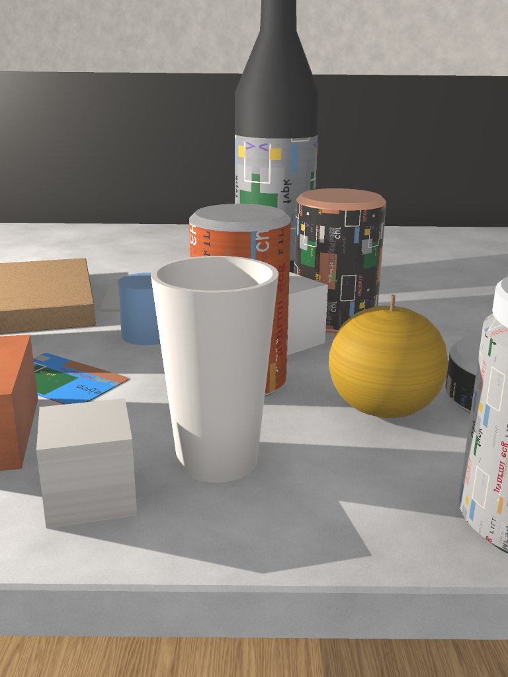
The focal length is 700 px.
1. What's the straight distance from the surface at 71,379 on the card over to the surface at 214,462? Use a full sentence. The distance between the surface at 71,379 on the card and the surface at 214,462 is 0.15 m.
The straight-line distance between the surface at 71,379 on the card and the surface at 214,462 is 0.15 m.
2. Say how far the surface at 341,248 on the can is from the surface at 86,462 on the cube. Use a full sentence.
The surface at 341,248 on the can and the surface at 86,462 on the cube are 0.265 m apart.
